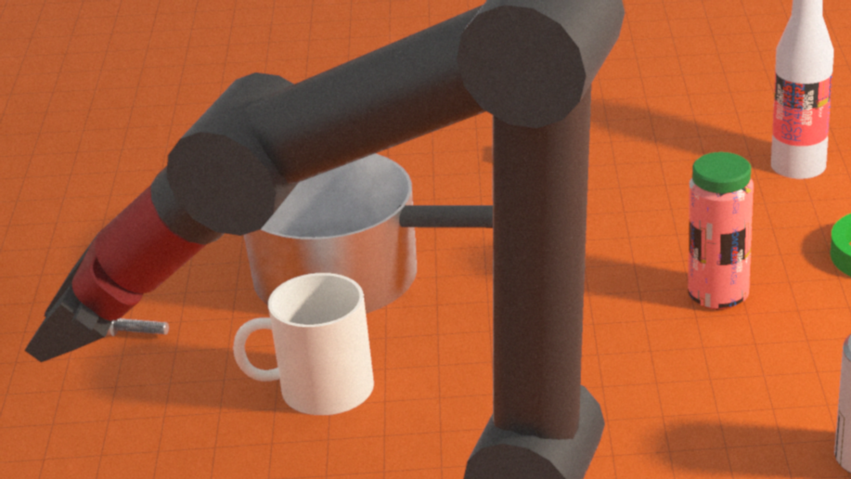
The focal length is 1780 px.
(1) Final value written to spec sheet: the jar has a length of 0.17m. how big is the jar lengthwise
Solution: 0.17m
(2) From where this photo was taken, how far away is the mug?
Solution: 1.75m
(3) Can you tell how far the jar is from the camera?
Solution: 1.87m
